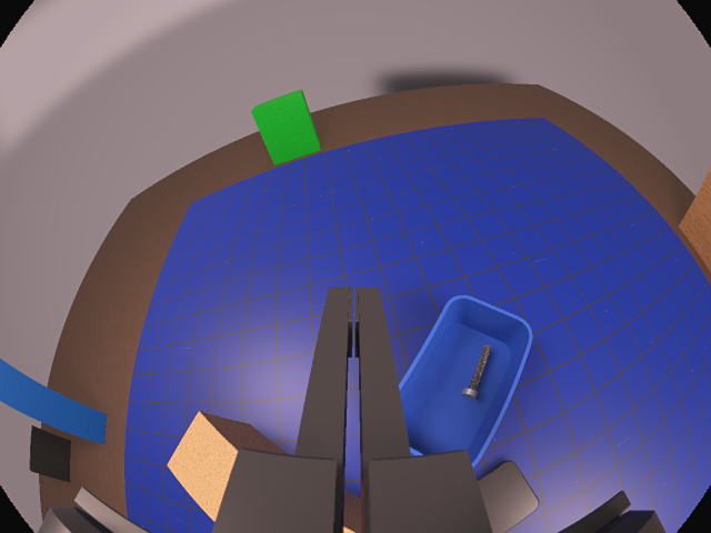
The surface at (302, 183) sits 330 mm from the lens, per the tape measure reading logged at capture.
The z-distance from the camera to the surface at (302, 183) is 330 mm.
